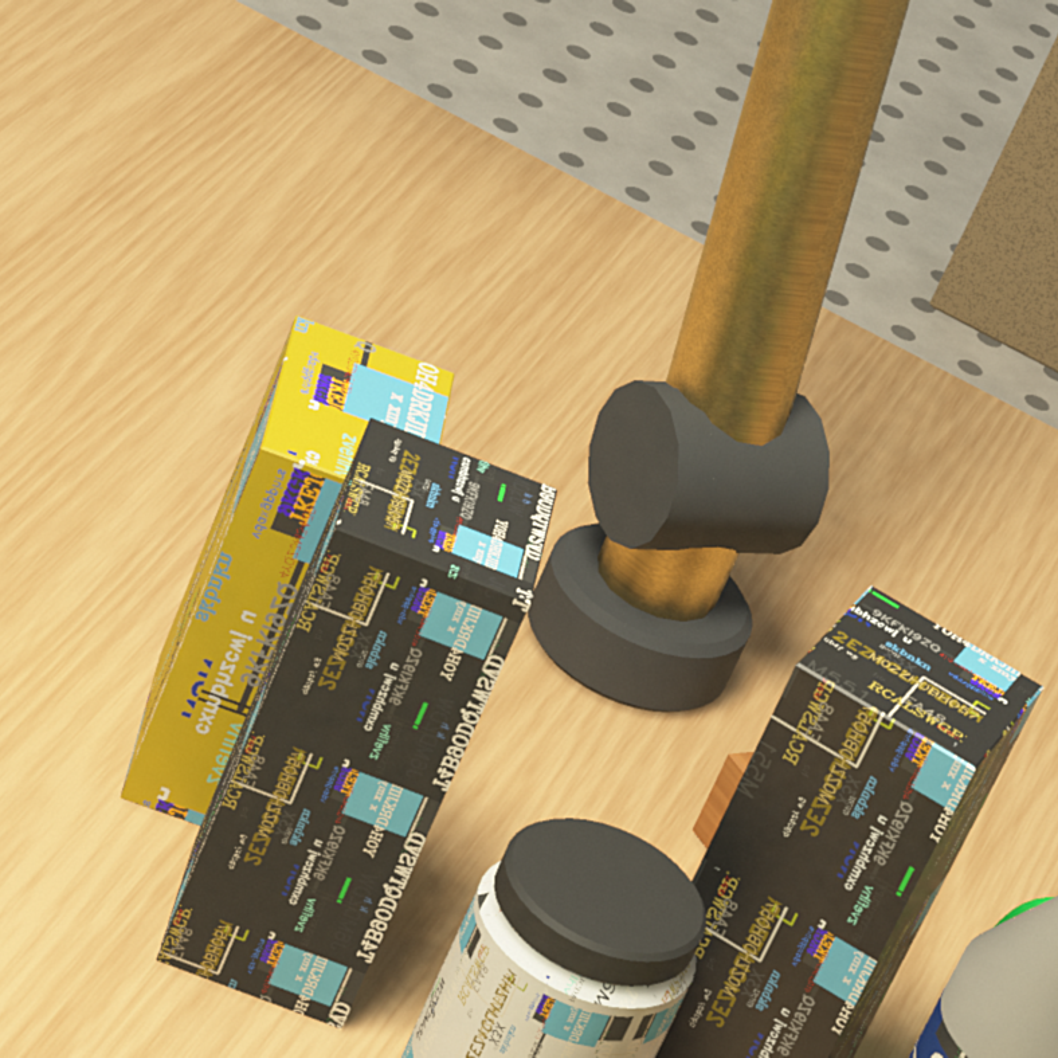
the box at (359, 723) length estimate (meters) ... 0.21
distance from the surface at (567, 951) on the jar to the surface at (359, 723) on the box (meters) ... 0.11
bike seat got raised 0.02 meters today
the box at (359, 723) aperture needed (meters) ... 0.07
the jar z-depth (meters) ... 1.68
